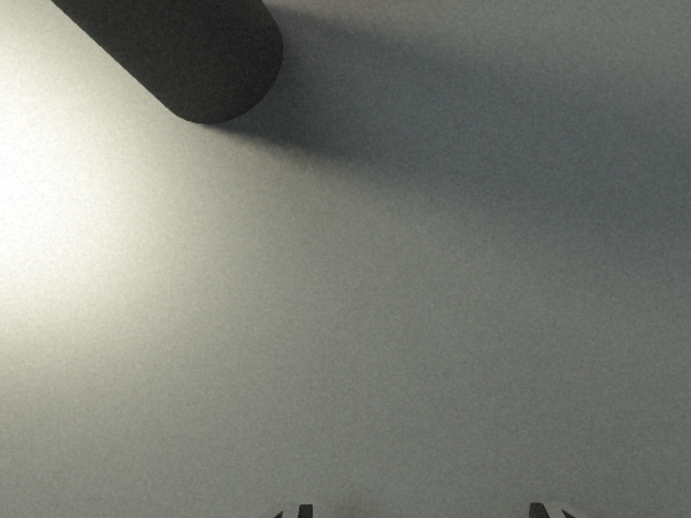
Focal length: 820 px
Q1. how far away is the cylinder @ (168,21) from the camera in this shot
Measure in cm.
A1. ~13.5 cm

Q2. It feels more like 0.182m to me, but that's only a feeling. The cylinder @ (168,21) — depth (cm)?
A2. ~13.5 cm

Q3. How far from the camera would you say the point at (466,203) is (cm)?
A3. ~14.9 cm

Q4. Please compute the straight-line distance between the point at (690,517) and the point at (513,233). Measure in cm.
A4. ~5.5 cm

